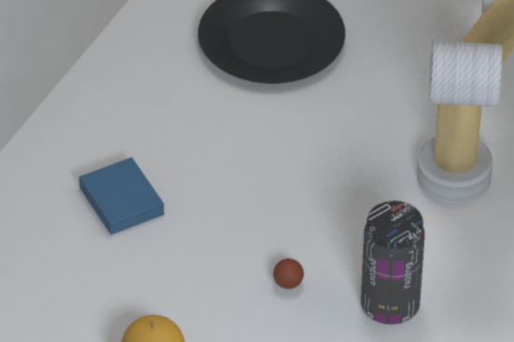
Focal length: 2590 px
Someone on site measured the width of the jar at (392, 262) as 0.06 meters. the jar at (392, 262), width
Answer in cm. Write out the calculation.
Physical span ≈ 6.0 cm, as given
Answer: 6.0 cm
